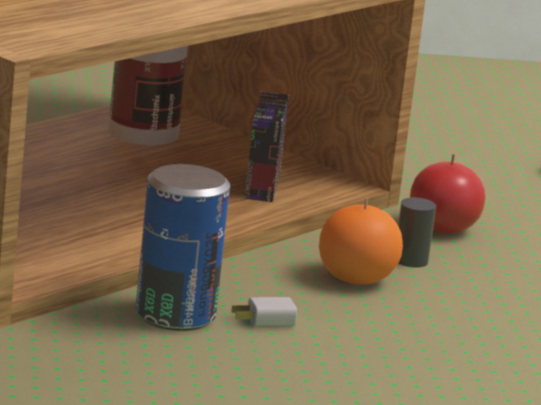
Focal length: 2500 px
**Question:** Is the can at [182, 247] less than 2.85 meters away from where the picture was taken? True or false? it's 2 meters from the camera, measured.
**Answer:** True

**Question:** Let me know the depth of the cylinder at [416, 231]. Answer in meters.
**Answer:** 2.2 meters.

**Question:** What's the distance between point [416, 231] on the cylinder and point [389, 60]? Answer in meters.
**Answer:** I get 0.19 meters.

